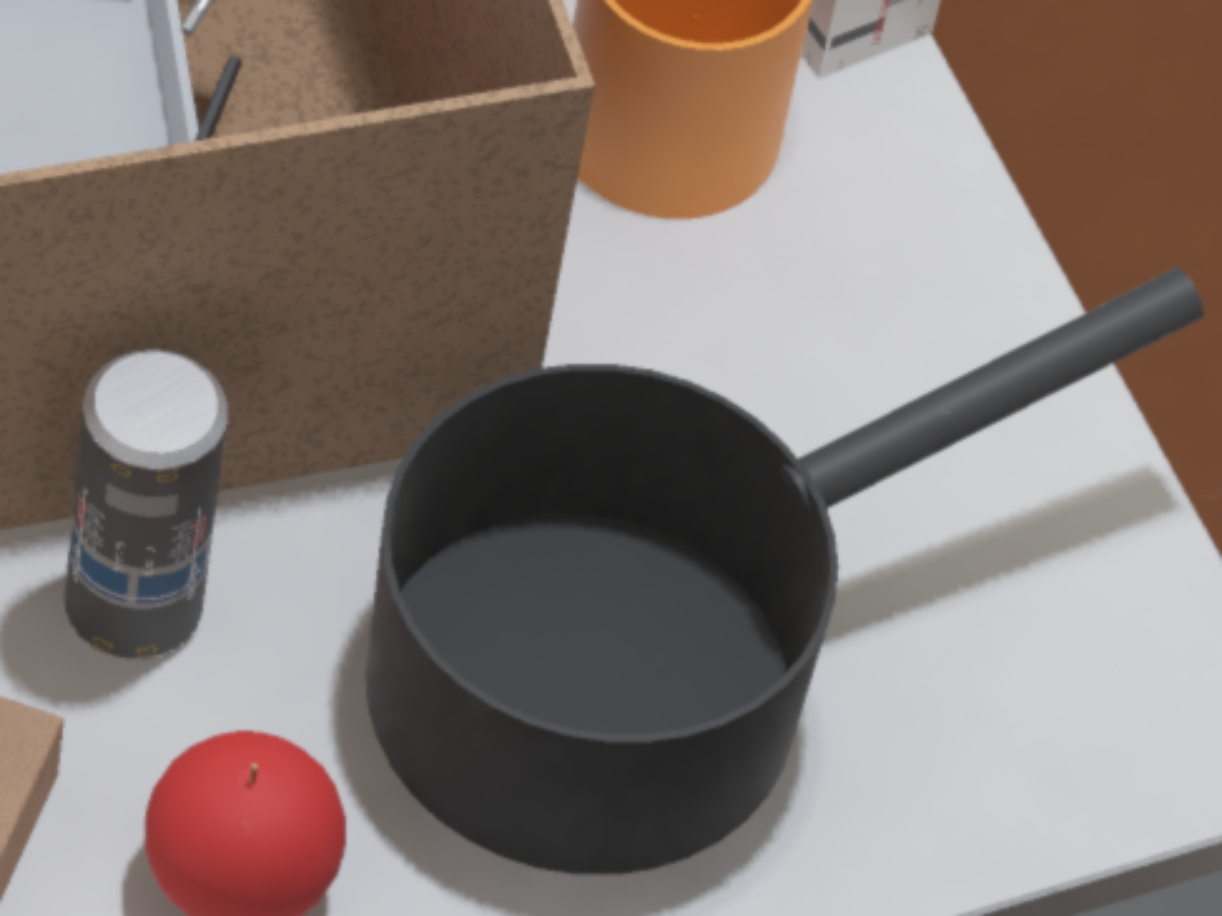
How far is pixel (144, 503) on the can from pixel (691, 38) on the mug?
0.4 meters

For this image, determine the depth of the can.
2.65 meters

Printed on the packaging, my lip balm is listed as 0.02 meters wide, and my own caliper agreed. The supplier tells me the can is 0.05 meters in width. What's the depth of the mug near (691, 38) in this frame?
2.83 meters

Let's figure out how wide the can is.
0.05 meters

